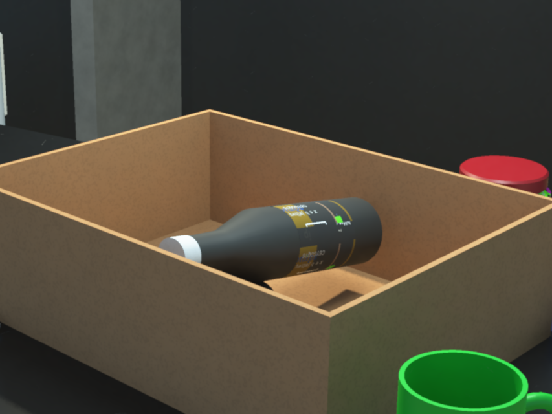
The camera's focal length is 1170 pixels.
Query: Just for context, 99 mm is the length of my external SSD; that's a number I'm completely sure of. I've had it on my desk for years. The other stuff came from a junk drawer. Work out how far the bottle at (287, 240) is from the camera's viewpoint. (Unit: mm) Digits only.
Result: 928
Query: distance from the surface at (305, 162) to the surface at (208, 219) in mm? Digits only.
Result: 157
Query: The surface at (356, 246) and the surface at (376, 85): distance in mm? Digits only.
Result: 2941
